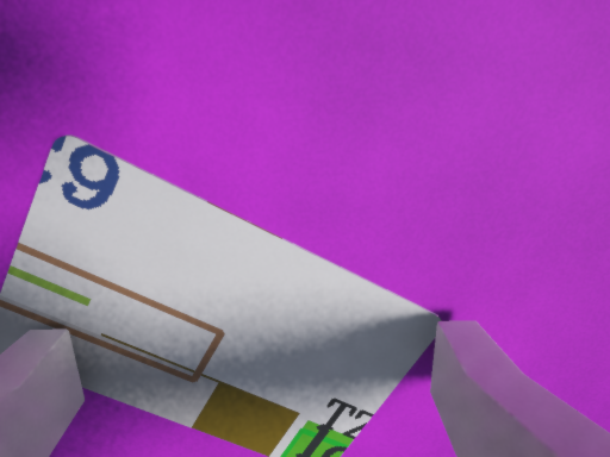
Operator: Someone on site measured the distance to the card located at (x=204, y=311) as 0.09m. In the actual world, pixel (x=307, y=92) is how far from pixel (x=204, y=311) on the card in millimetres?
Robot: It comes to 47 mm.
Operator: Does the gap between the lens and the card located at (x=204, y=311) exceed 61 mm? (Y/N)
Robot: Y.
